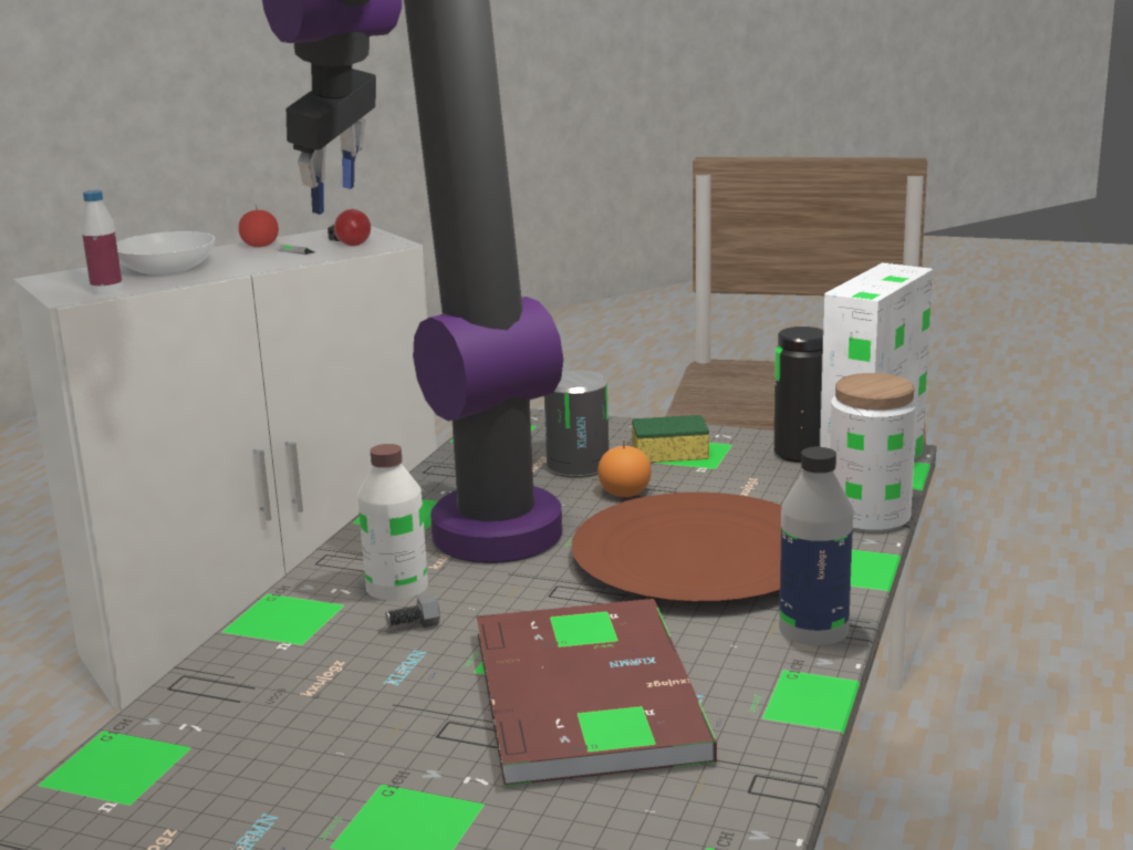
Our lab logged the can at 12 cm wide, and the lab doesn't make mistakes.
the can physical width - 12 cm
